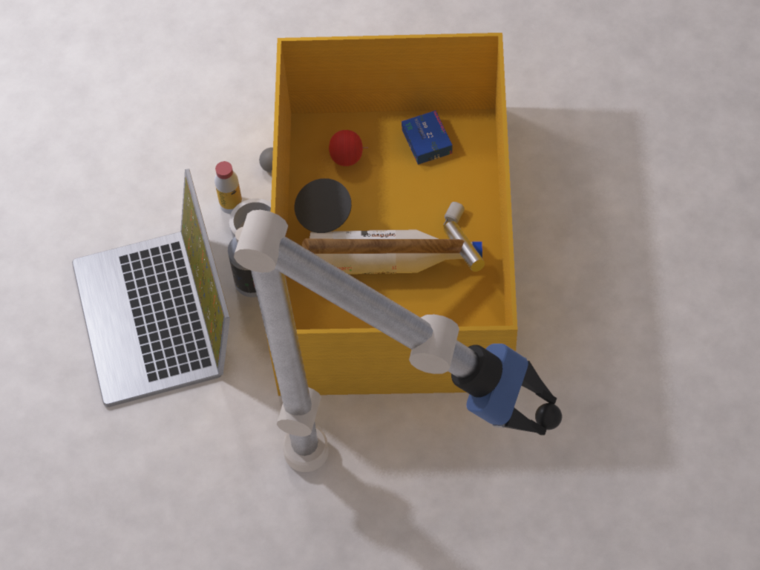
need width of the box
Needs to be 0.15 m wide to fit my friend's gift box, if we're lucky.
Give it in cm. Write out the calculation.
Distance: about 301.6 cm
Endpoints: (409, 145), (444, 129)
Apparent size = sqrt((444 - 409)^2 + (145 - 129)^2) = 38 px
Focal length: about 1630 px
Actual size = distance * apparent size / focal length = 301.6 * 38 / 1630 = 7.0 cm
